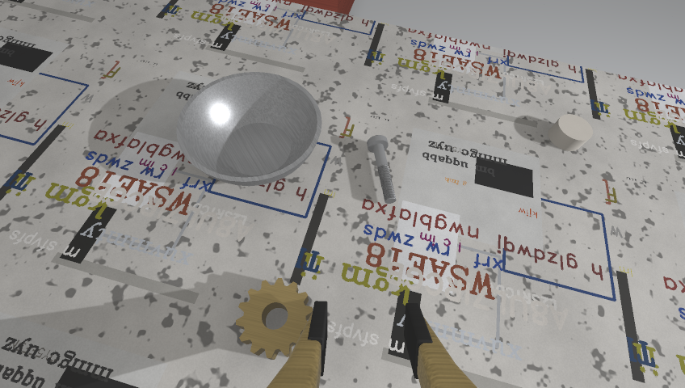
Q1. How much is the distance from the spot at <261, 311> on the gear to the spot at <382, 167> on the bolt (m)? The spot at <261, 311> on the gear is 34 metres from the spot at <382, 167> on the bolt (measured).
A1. 34 metres can't be right. It looks like about 0.12 metres.

